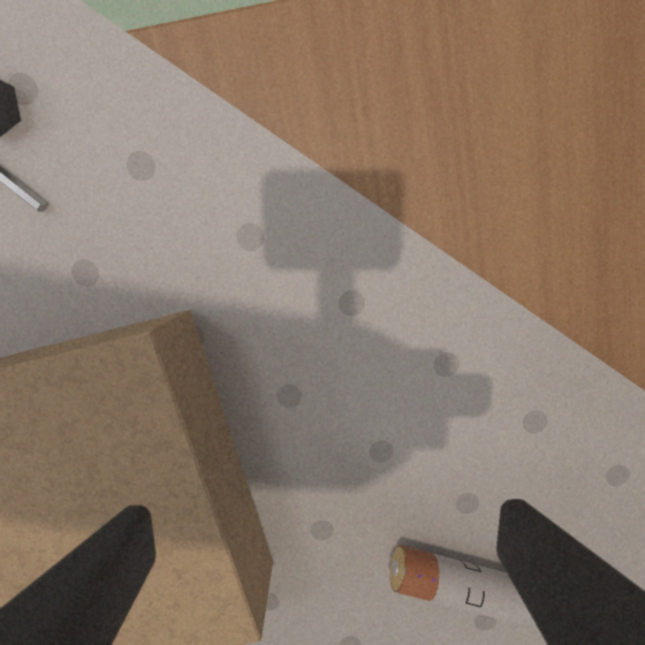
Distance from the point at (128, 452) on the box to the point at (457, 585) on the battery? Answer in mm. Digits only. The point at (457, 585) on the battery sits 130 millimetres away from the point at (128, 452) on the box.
130
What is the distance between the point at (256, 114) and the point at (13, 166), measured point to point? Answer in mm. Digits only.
83
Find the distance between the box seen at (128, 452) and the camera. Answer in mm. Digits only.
115
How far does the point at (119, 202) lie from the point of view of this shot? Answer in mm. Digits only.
133
